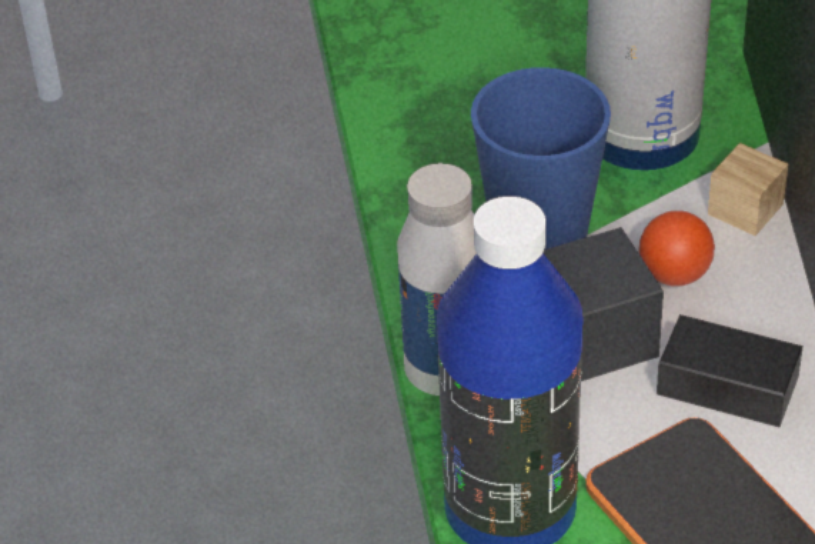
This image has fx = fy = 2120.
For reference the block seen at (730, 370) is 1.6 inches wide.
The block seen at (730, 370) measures 1.6 inches across.
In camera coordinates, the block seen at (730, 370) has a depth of 40.2 inches.
